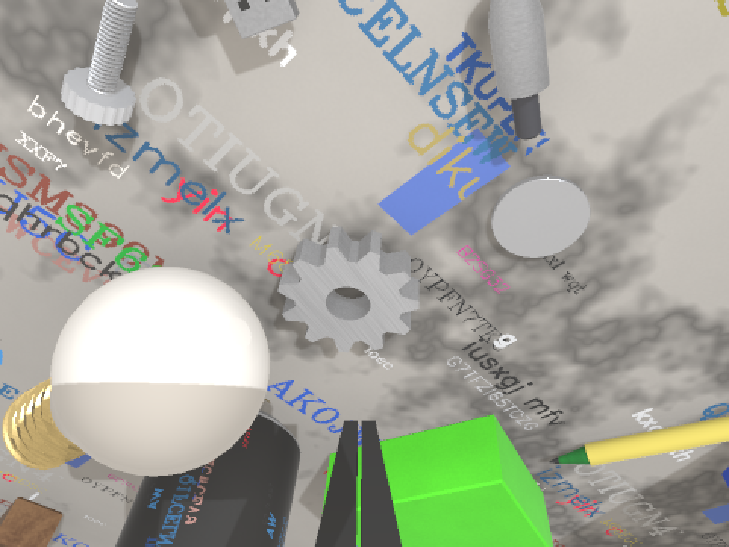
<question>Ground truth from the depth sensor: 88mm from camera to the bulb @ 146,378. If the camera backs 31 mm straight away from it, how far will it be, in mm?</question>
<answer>119</answer>
